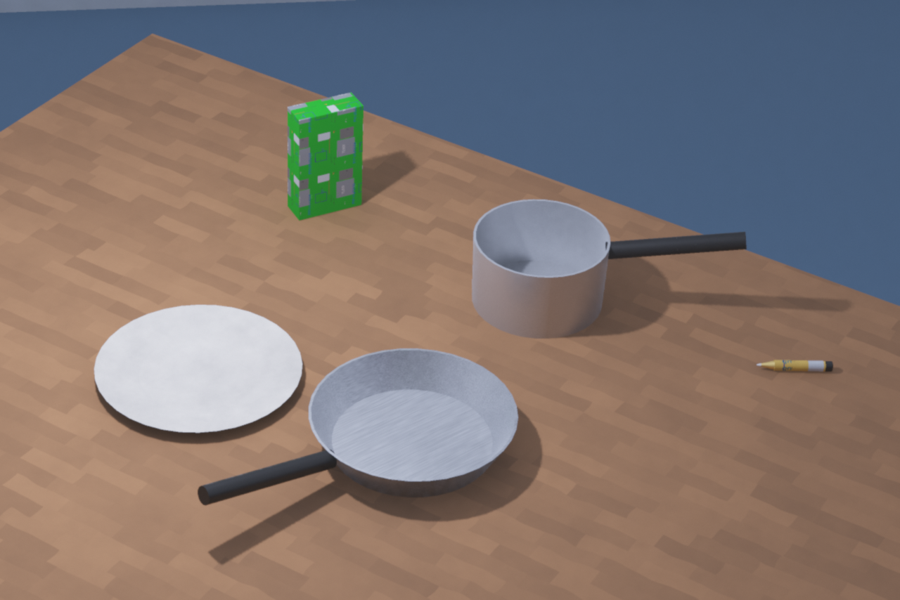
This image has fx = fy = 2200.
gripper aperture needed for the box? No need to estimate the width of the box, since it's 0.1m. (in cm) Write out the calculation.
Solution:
Physical size ~ 10.0 cm (given)
So the width is 10.0 cm.
